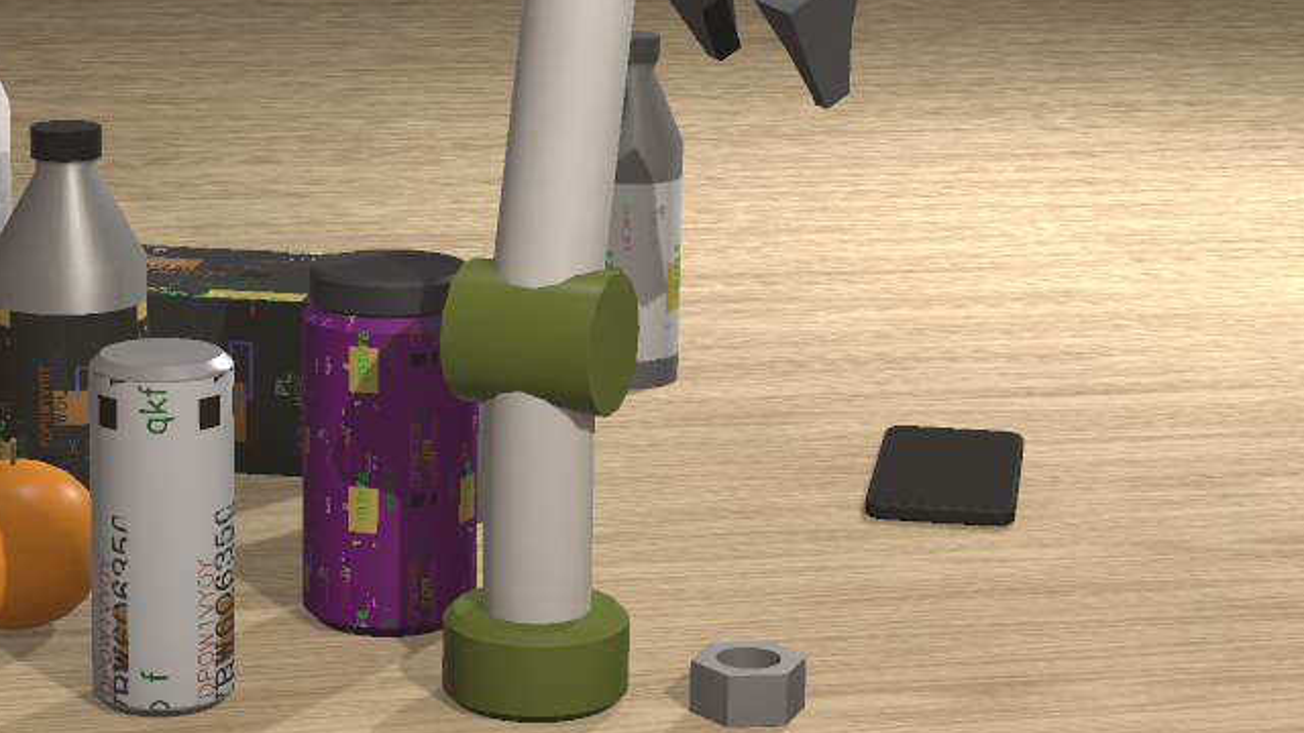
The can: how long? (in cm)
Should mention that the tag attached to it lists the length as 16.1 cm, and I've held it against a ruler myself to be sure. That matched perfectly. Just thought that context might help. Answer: 16.1 cm
